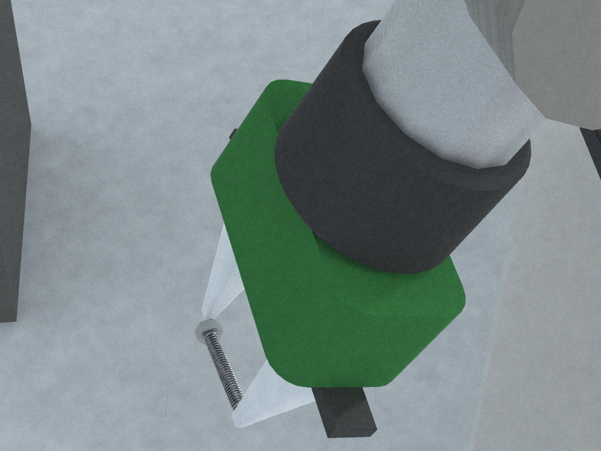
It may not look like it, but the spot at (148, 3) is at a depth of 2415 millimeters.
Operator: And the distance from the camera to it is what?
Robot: 2415 millimeters, going by the figure you gave.
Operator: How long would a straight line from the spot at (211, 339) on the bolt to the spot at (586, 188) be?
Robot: Straight line: 810 millimeters.
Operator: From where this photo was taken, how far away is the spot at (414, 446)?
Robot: The depth is 1682 millimeters.
